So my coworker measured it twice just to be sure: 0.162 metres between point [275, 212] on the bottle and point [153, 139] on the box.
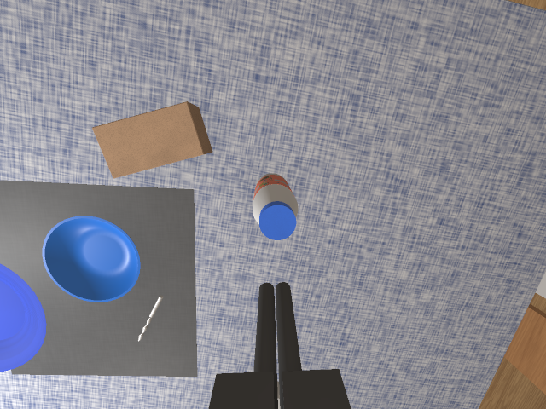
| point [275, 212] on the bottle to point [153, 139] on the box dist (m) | 0.162 |
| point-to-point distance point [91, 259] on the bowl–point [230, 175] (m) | 0.223 |
